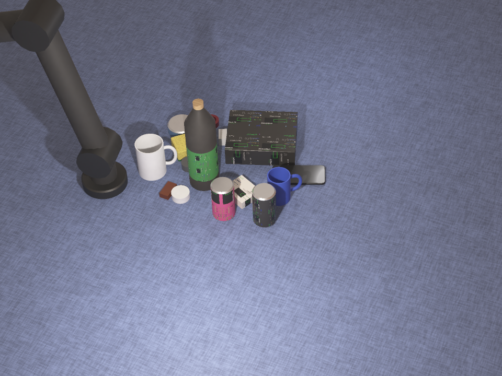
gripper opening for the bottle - 0.3 ft
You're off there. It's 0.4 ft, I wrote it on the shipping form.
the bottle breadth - 0.4 ft
